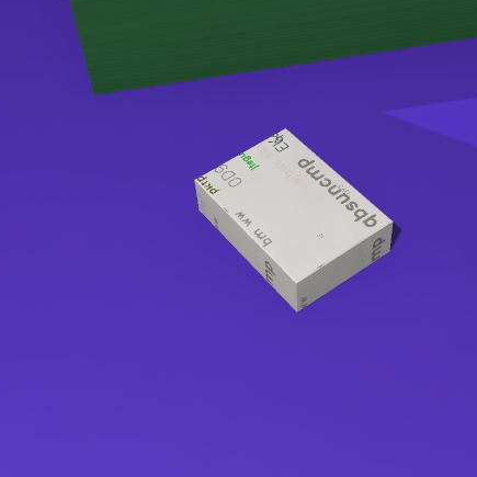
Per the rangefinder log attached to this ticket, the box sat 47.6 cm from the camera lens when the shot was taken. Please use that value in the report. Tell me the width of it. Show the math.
Distance = 47.6 cm (from the question)
Edges: (238, 156), (352, 274)
Span in the image = sqrt((352 - 238)^2 + (274 - 156)^2) = 164 px
Focal length: about 870 px
True span = distance * span in the image / focal length = 47.6 * 164 / 870 = 9.0 cm
